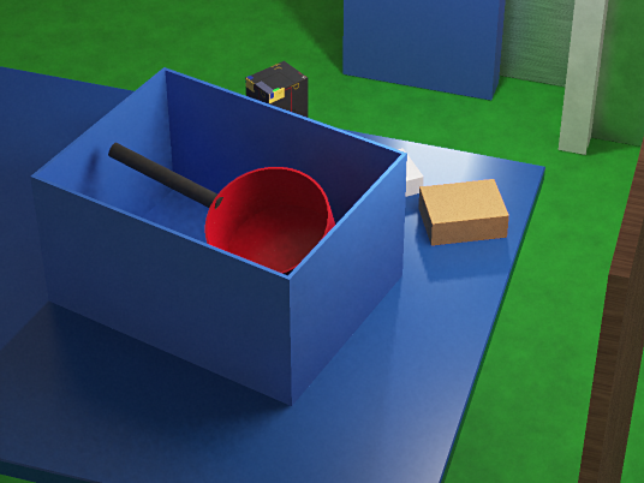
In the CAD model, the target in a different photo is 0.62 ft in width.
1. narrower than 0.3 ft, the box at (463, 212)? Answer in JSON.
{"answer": false}
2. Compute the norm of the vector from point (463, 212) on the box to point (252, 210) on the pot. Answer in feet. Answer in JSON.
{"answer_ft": 1}
